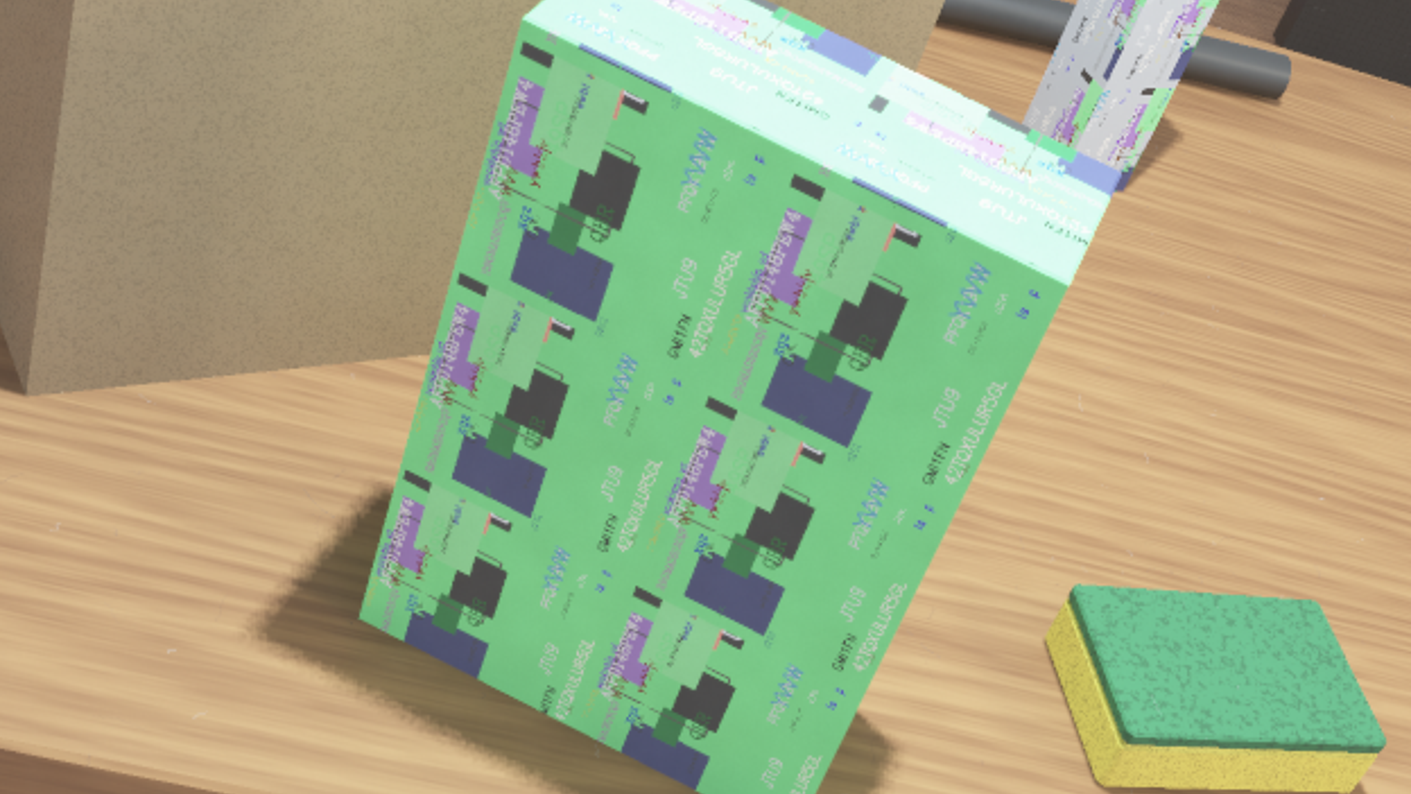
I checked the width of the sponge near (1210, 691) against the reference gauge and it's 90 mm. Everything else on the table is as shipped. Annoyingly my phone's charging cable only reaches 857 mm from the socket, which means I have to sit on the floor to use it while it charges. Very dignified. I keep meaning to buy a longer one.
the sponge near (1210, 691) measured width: 90 mm
